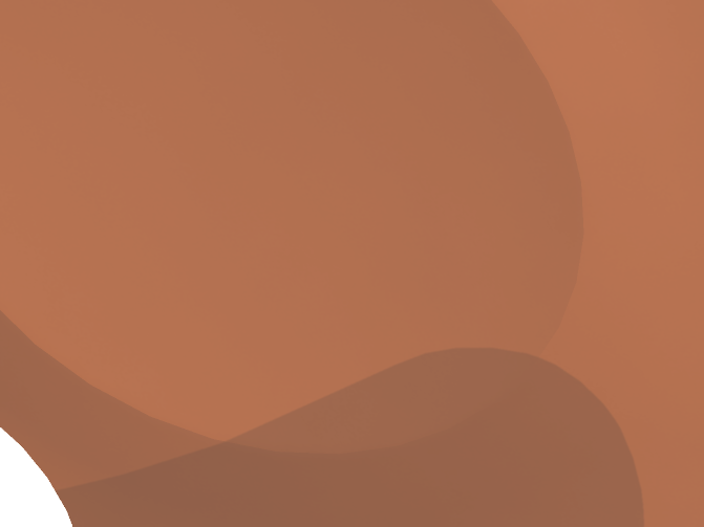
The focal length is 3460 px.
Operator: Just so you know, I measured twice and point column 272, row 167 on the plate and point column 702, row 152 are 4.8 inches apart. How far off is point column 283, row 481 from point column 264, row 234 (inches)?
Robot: The Euclidean distance from point column 264, row 234 to point column 283, row 481 measures 2.9 inches.
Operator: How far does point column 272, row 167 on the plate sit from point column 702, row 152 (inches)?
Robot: Between point column 272, row 167 on the plate and point column 702, row 152, the distance is 4.8 inches.
